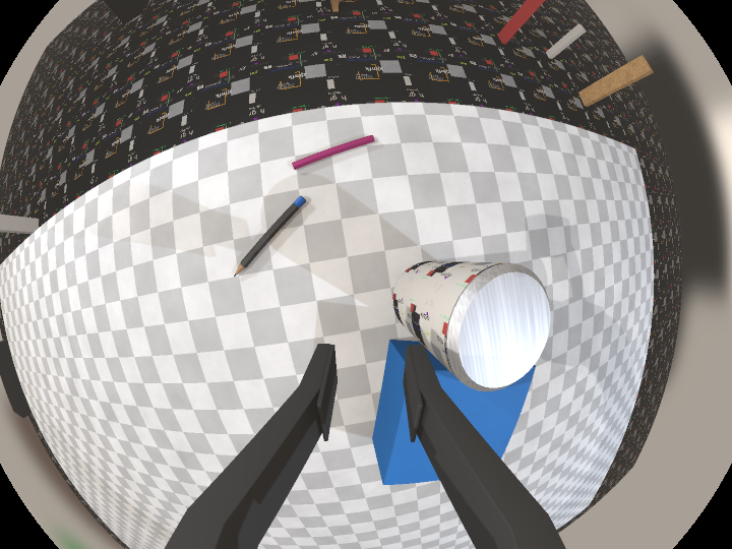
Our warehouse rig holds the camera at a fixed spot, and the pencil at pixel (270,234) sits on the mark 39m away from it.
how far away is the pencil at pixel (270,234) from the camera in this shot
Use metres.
About 0.202m, going by the photo. Is 39m a typo?
